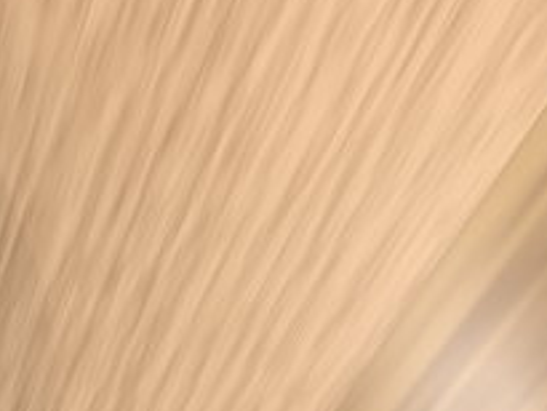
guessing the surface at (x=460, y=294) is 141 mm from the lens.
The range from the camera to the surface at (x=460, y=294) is 127 mm.
